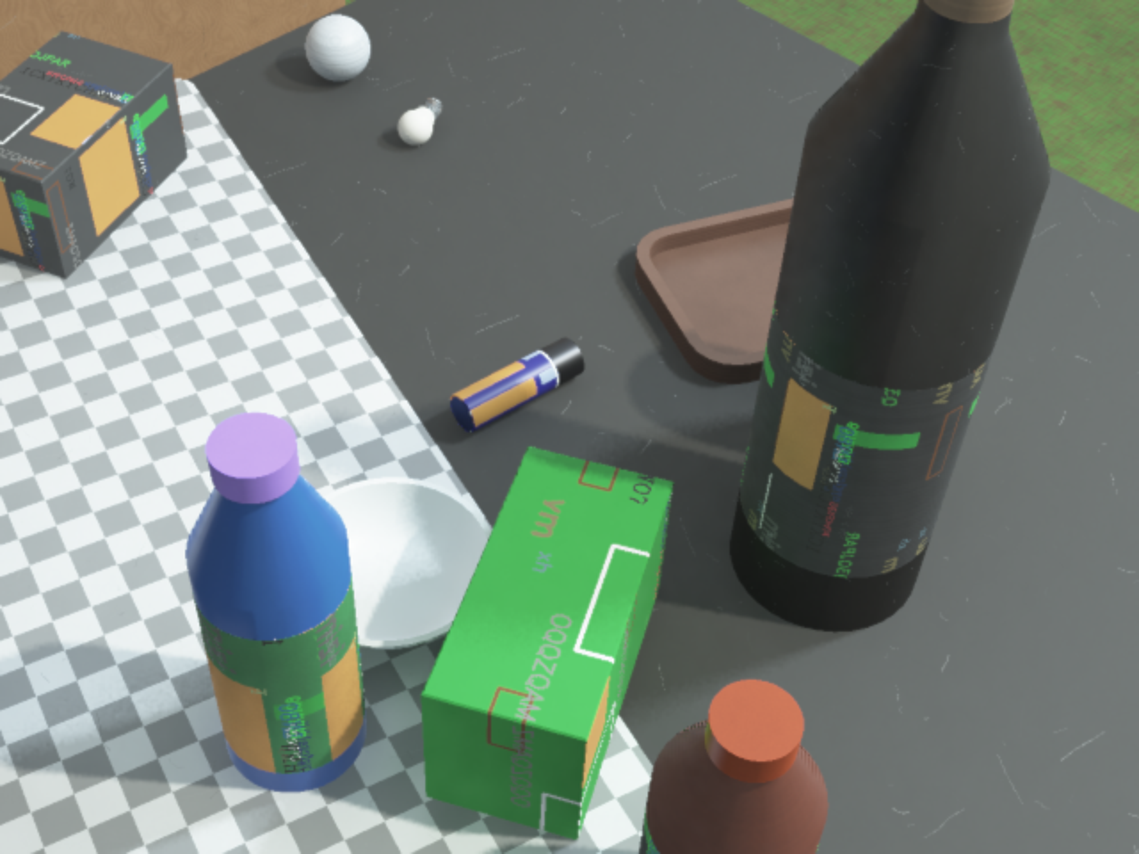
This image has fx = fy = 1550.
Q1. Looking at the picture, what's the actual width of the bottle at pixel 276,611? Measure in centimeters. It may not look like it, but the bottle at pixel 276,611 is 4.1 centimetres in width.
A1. 4.1

